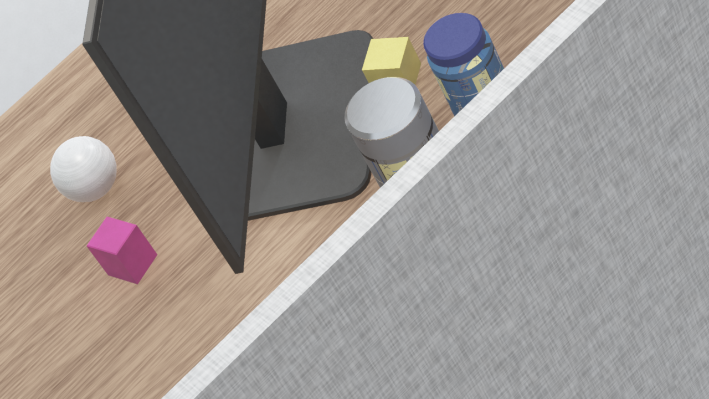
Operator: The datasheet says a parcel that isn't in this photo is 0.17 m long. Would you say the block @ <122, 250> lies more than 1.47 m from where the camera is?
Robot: Yes
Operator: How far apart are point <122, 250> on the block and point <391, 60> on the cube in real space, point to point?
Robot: The distance from point <122, 250> on the block to point <391, 60> on the cube is 0.32 m.
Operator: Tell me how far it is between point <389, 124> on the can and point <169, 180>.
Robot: The direct distance between point <389, 124> on the can and point <169, 180> works out to 0.31 m.
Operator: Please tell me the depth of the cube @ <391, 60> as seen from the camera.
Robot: Along the camera's viewing axis, the cube @ <391, 60> is 2.02 m out.
